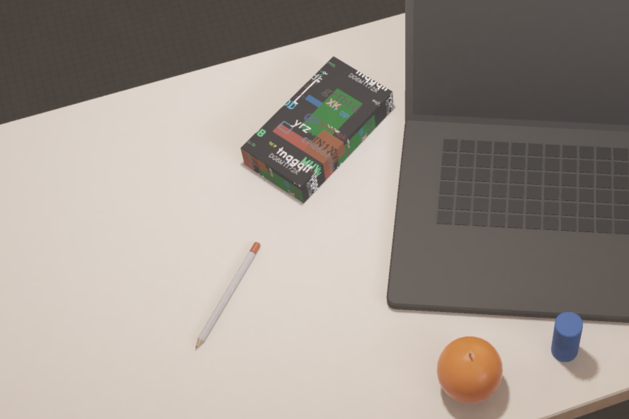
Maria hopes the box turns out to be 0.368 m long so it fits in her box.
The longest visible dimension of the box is 0.166 m.
